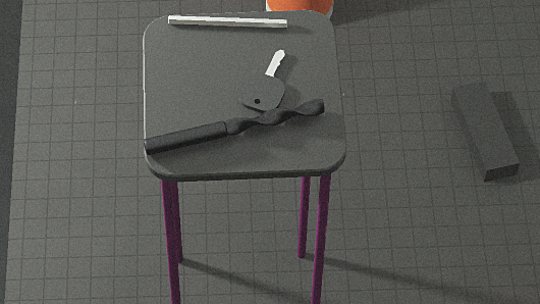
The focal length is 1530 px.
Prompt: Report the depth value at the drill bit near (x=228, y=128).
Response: 954 mm

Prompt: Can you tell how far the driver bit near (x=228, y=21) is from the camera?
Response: 1004 mm

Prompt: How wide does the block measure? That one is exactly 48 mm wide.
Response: 48 mm

